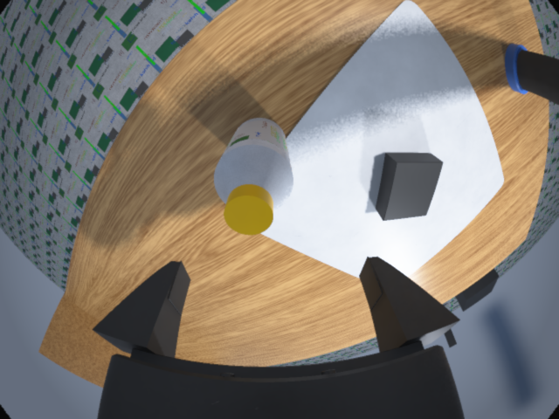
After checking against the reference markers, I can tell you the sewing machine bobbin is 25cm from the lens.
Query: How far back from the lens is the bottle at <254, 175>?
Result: 13cm
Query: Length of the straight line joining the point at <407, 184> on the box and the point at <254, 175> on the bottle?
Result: 21cm
